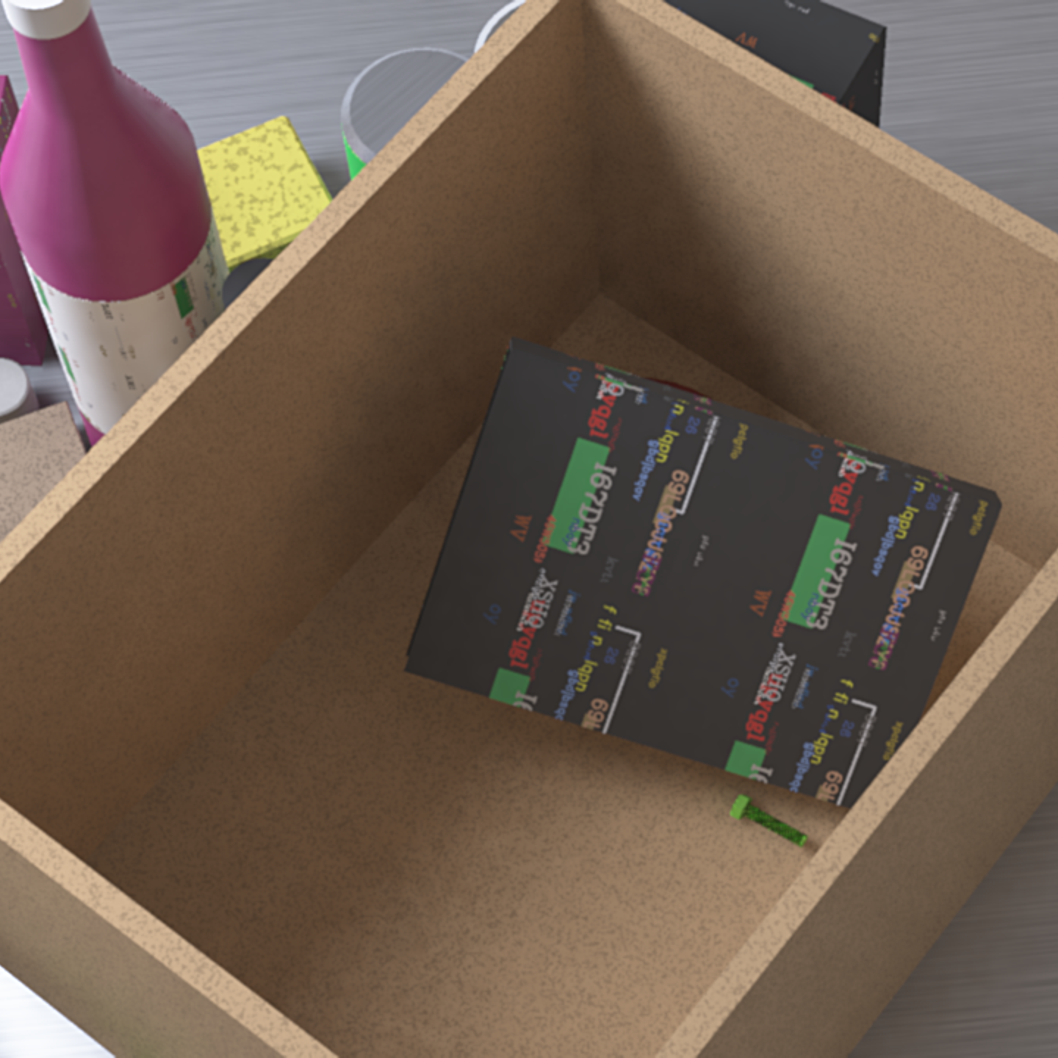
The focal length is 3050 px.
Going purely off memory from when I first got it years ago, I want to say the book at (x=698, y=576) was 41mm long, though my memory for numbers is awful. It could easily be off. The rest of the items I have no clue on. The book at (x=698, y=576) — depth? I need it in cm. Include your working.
Physical span ≈ 19.9 cm
Opposite edges: (455, 503), (942, 658)
Span in pixels = √((942 − 455)² + (658 − 503)²) = 511 px
Depth = focal length × physical span ÷ span in pixels = 3050 × 19.9 ÷ 511 = 118.8 cm
